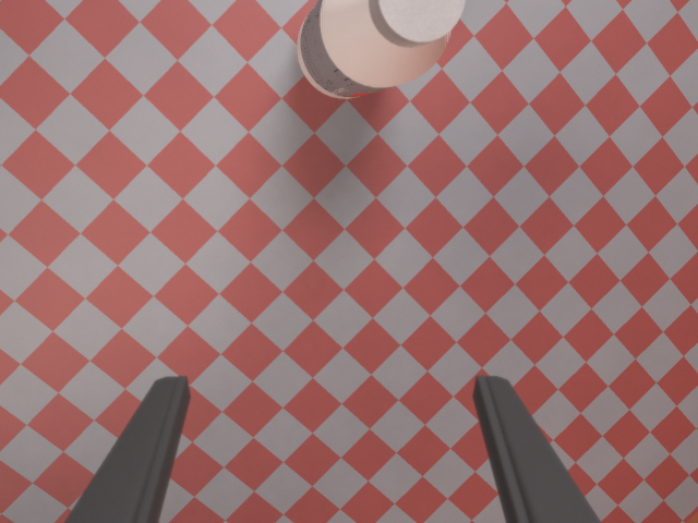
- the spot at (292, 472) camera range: 14.2 inches
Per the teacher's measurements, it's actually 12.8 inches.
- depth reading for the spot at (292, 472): 12.8 inches
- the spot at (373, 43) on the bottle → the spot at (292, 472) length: 9.1 inches
